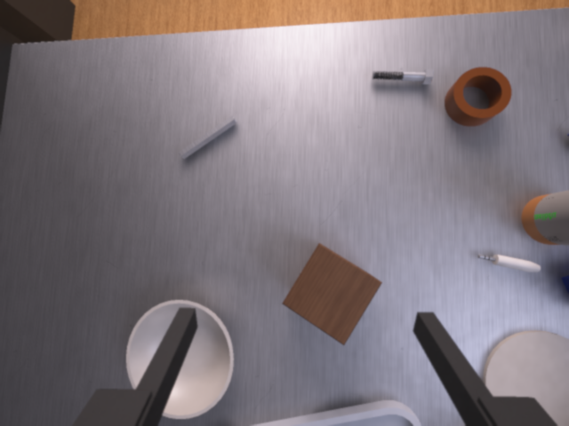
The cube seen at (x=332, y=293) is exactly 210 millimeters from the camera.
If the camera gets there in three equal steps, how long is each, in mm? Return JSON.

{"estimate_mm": 70}

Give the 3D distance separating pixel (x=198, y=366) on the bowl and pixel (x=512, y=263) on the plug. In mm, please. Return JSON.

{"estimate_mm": 302}

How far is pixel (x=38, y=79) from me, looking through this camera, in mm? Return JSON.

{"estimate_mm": 331}

